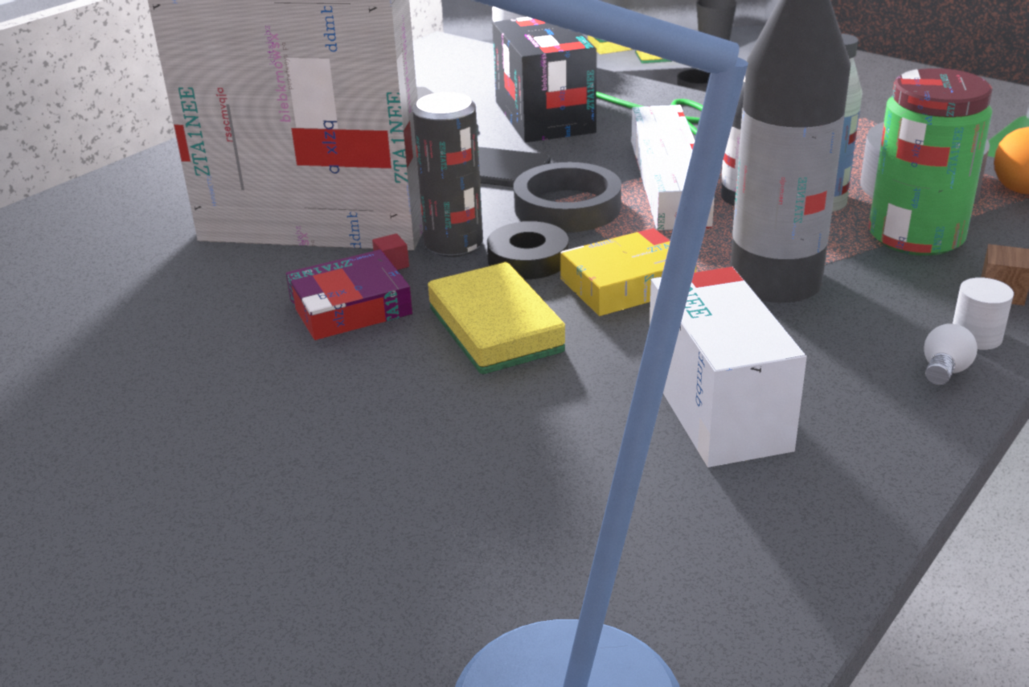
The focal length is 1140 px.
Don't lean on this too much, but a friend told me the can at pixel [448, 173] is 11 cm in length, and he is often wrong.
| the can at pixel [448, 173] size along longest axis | 14 cm |
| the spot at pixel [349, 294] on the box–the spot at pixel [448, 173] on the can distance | 13.9 cm |
